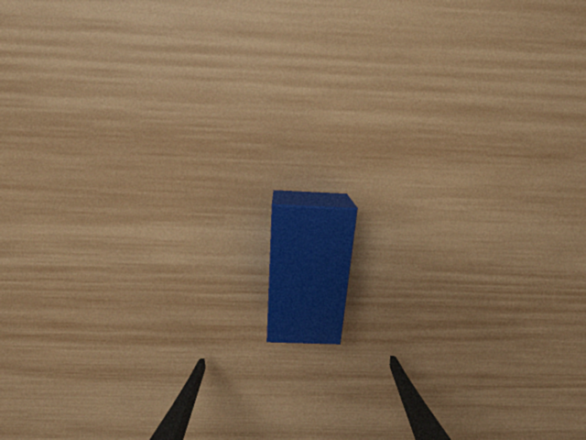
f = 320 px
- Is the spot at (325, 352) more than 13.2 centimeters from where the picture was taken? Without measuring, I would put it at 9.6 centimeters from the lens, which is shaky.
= yes
